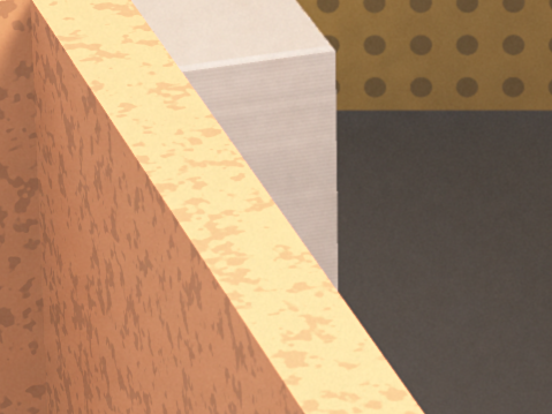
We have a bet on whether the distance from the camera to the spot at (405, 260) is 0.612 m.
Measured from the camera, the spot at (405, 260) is 0.781 m away.
